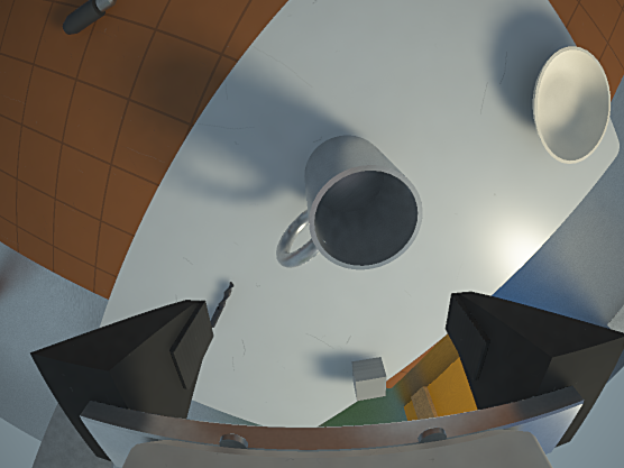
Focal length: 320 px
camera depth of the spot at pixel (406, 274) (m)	0.298
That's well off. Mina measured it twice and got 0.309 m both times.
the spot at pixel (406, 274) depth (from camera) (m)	0.309
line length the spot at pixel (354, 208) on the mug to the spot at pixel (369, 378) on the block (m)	0.208
